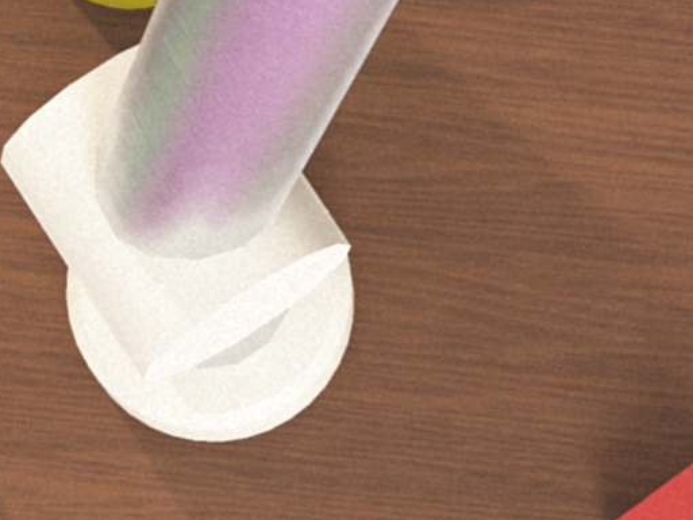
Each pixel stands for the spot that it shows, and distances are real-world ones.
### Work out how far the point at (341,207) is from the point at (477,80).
Approx. 5.6 cm

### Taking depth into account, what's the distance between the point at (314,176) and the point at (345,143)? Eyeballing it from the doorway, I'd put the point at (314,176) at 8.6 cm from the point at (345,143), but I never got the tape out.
Approx. 1.4 cm

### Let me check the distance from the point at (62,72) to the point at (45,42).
Approx. 1.1 cm

